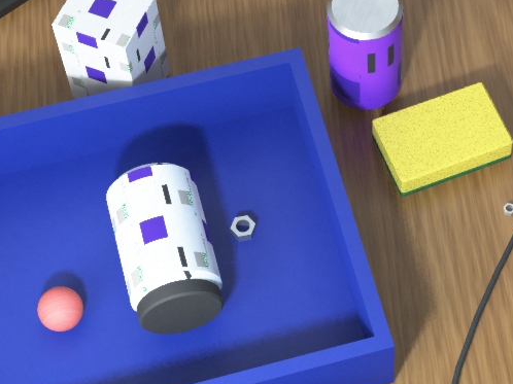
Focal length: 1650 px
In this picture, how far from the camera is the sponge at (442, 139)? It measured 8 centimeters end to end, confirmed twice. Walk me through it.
Actual span ~ 8.0 cm (from the question)
Edge pixels: (383, 159), (500, 117)
Span in the image = sqrt((500 - 383)**2 + (159 - 117)**2) = 124 px
Distance from the camera = focal length * actual span / span in the image = 1650 * 8.0 / 124 = 106.5 cm
